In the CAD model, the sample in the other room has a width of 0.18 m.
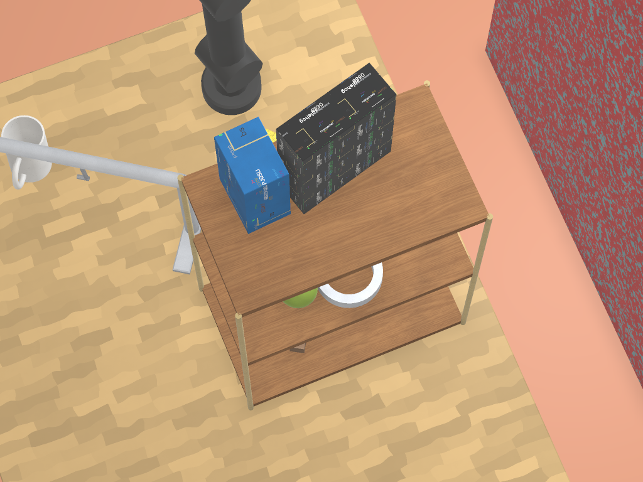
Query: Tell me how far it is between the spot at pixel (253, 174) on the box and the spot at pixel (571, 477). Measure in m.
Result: 1.49 m.
